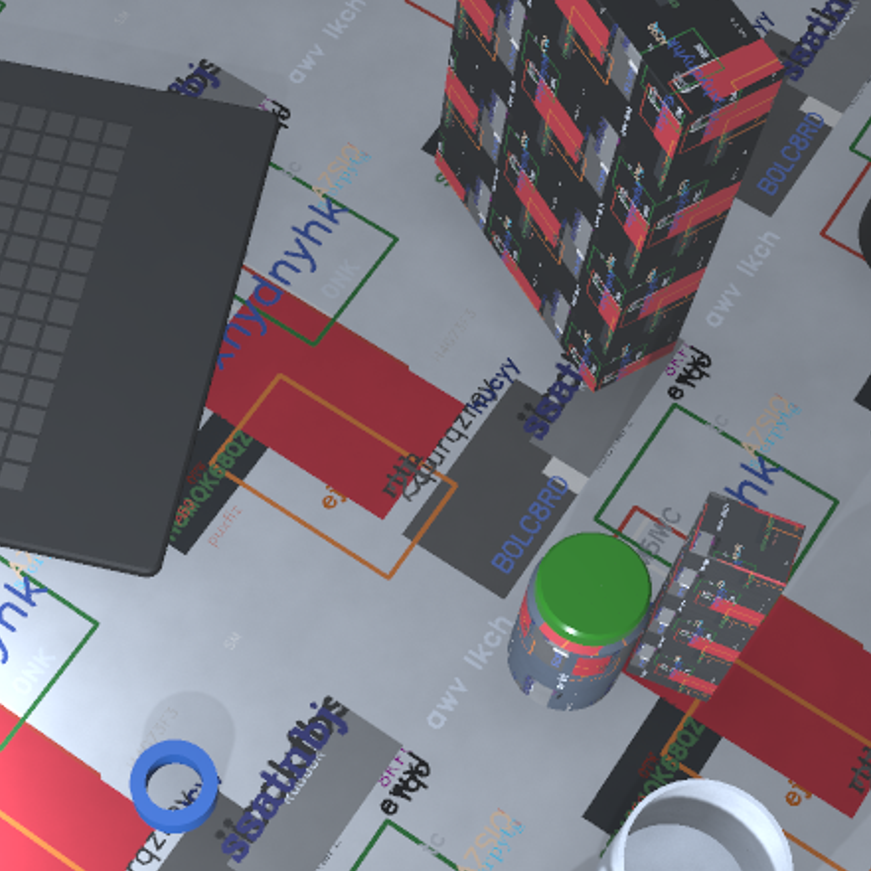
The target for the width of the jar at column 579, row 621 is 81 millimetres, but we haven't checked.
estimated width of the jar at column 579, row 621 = 60 millimetres
